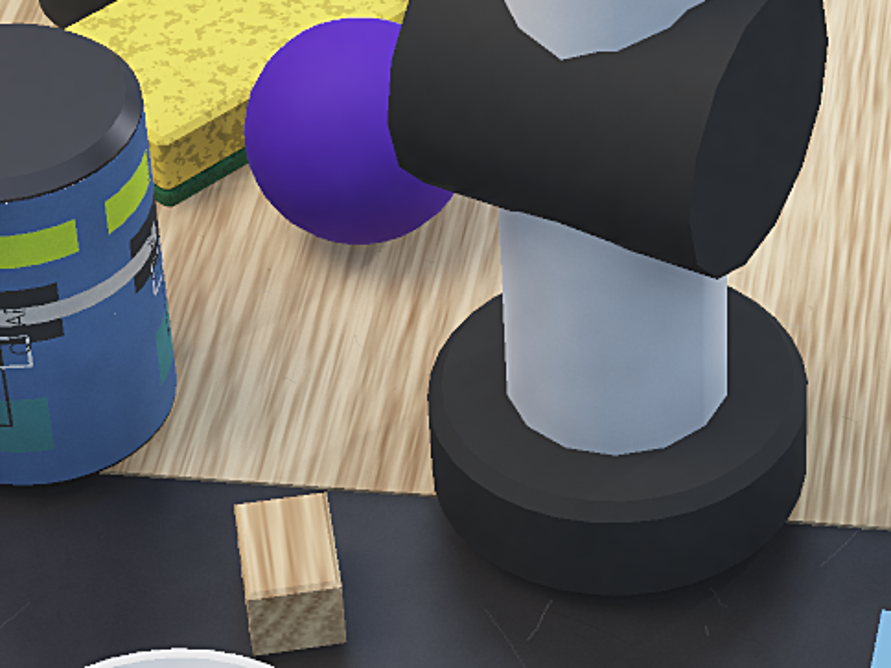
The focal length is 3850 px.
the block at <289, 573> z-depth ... 100.2 centimeters
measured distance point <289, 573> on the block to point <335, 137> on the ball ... 14.6 centimeters
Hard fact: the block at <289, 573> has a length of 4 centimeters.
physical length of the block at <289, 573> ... 4 centimeters
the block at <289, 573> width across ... 2.4 centimeters
